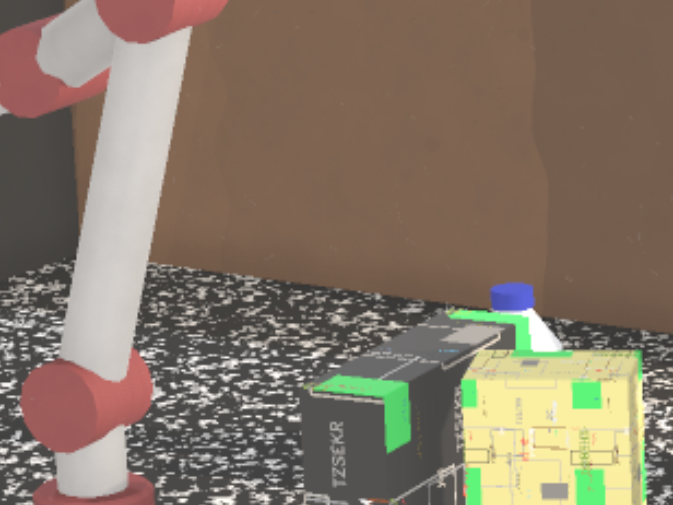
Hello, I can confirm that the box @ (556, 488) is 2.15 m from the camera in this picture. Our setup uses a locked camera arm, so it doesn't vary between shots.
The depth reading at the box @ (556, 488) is 2.15 m.
